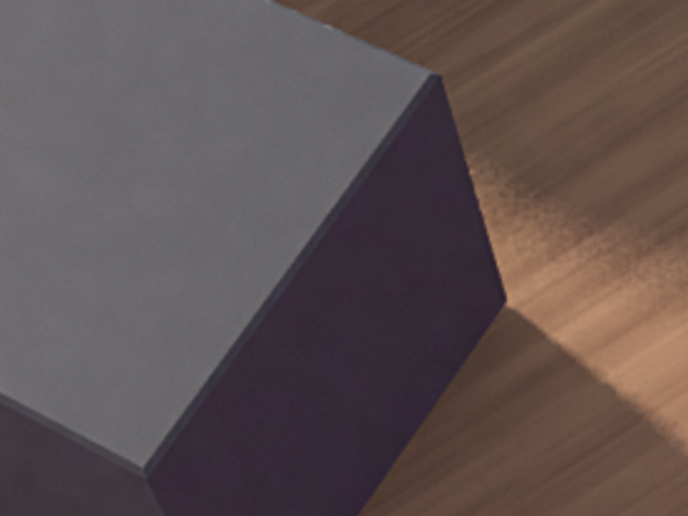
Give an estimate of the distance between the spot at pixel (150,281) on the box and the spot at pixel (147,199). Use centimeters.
1.2
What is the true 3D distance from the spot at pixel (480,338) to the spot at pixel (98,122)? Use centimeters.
6.6
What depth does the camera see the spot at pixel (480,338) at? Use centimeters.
45.3
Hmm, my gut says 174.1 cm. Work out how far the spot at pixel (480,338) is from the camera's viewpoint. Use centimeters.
45.3
